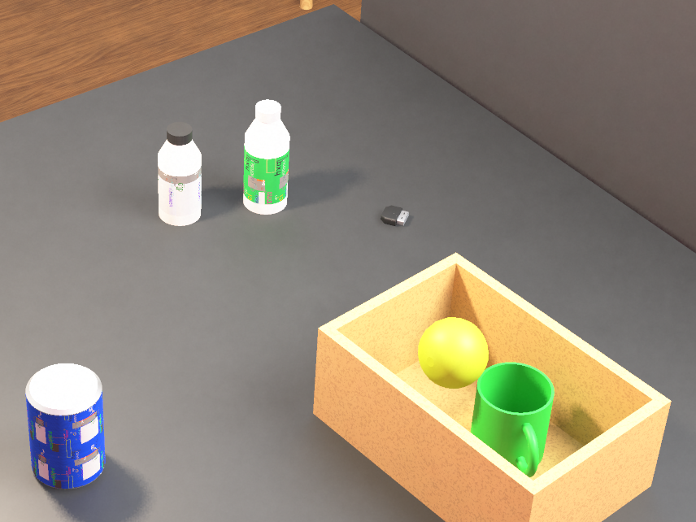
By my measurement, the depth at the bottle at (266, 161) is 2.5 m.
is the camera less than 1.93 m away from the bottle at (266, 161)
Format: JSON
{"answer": false}
